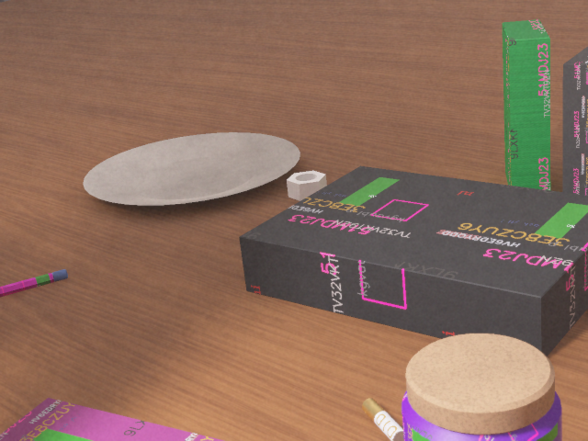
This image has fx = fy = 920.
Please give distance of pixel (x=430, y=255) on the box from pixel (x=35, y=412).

31.5 cm

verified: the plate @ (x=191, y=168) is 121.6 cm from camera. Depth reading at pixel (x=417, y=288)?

74.2 cm

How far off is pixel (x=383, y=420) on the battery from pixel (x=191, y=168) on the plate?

64.8 cm

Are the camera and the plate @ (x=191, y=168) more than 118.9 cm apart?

yes

